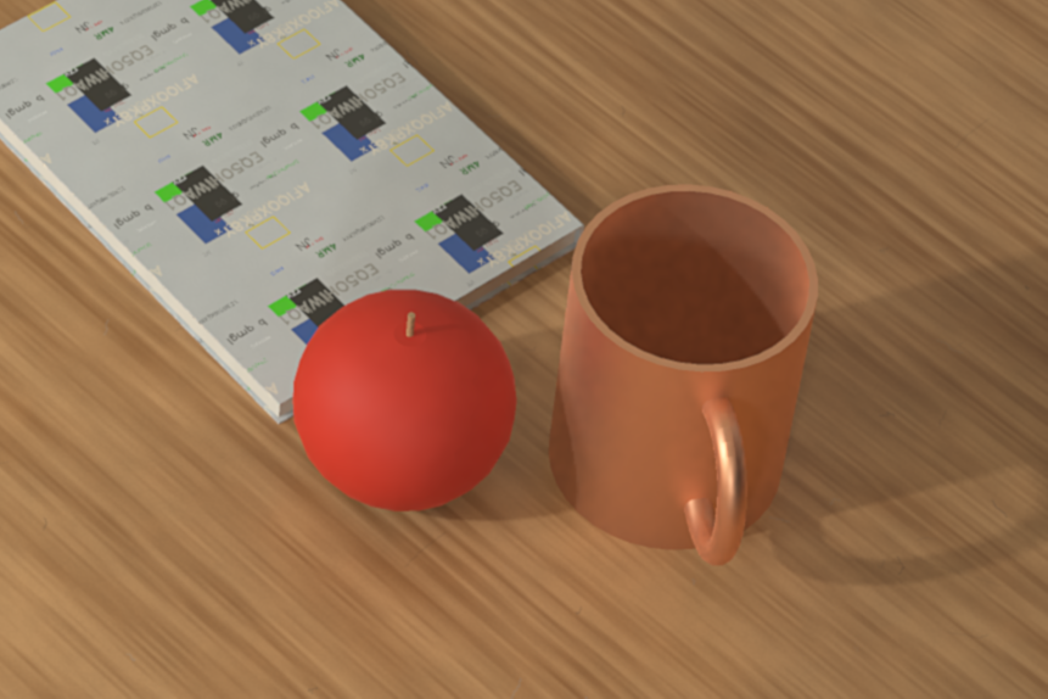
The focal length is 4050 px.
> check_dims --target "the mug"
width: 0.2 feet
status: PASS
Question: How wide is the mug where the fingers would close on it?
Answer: 0.2 feet wide.

